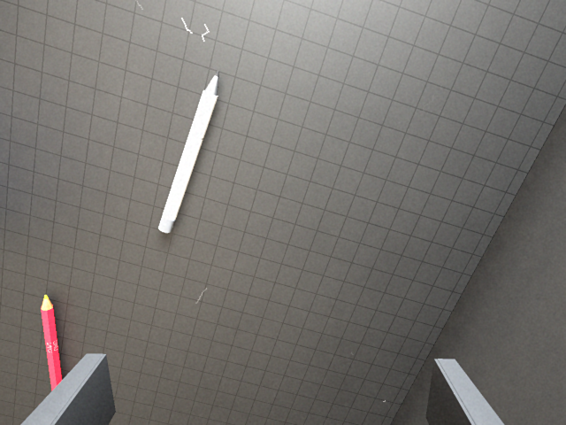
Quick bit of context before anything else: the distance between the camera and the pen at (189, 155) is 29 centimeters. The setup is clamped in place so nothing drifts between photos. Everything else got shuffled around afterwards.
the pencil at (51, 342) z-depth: 35 centimeters
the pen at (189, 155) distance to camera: 29 centimeters
